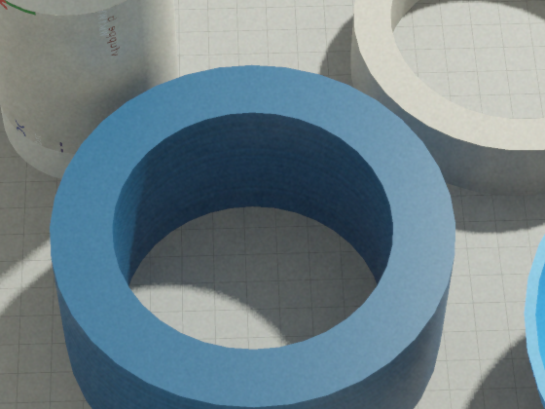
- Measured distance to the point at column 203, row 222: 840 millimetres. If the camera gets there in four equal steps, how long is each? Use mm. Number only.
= 210
